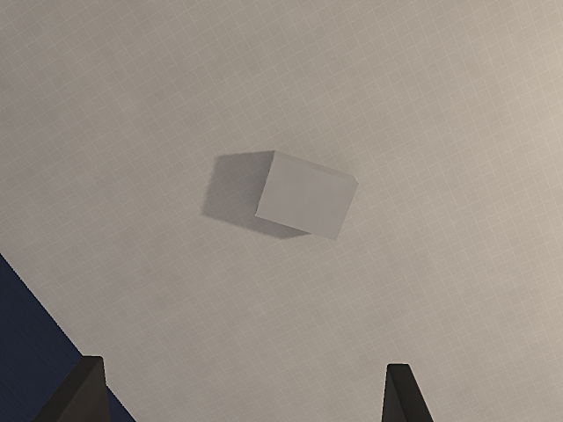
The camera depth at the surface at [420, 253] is 35 centimetres.
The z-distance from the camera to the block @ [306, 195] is 31 centimetres.
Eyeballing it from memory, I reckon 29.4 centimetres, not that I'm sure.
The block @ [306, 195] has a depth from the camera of 31 centimetres.
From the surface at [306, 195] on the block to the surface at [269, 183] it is 2.8 centimetres.
